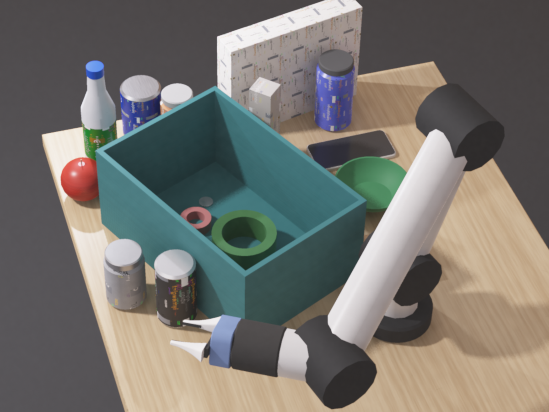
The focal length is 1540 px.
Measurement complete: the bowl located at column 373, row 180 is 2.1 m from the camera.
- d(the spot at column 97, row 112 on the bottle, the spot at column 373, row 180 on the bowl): 0.4 m
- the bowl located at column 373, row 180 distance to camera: 2.1 m
